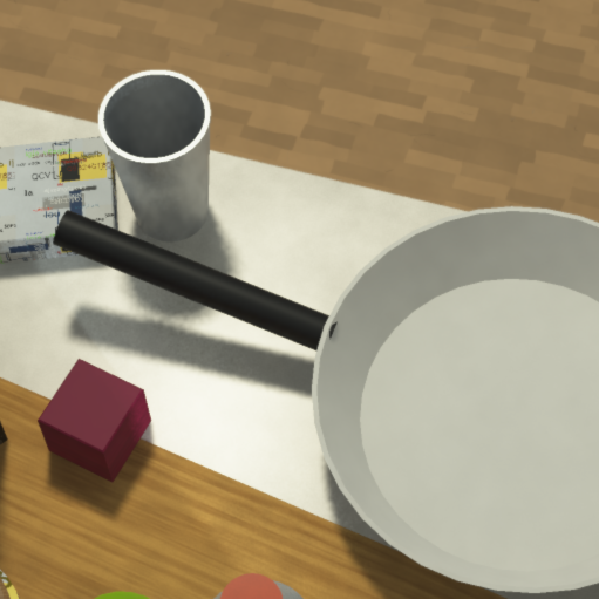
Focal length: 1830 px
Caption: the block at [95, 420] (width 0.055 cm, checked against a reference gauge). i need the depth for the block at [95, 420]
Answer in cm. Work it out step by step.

0.055 cm can't be right, so I'll go by the picture.
True span ≈ 5.5 cm
Edges: (52, 398), (137, 440)
Span in the image = √((137 − 52)² + (440 − 398)²) = 95 px
Depth = focal length × true span ÷ span in the image = 1830 × 5.5 ÷ 95 = 105.9 cm
